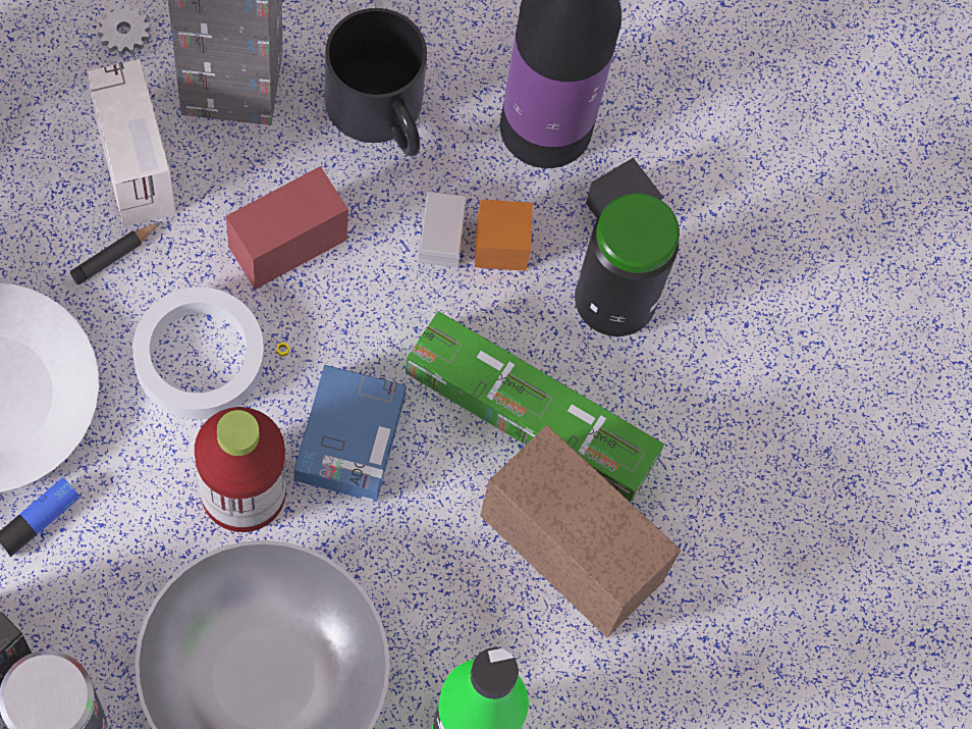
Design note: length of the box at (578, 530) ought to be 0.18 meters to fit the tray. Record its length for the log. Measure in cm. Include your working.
Distance ≈ 161.6 cm
Opposite edges: (507, 463), (646, 596)
Size in the image = sqrt((646 - 507)^2 + (596 - 463)^2) = 192 px
Focal length ≈ 2240 px
Physical size = distance * size in the image / focal length = 161.6 * 192 / 2240 = 13.9 cm
